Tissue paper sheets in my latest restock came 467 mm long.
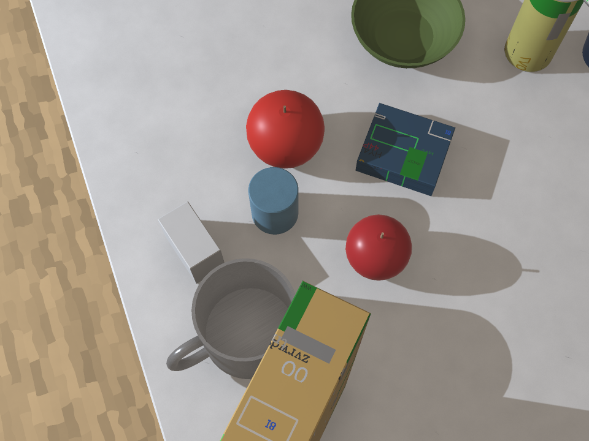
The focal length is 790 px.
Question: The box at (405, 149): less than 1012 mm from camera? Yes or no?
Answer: Yes.

